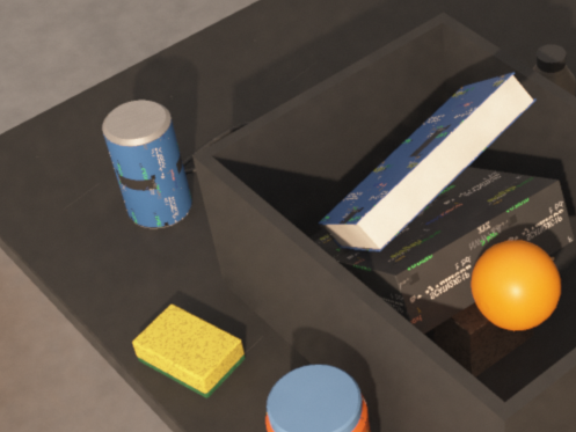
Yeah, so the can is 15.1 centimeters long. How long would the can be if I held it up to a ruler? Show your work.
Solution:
Real size = 15.1 cm (your figure)
No estimate is needed, so the answer is 15.1 cm.
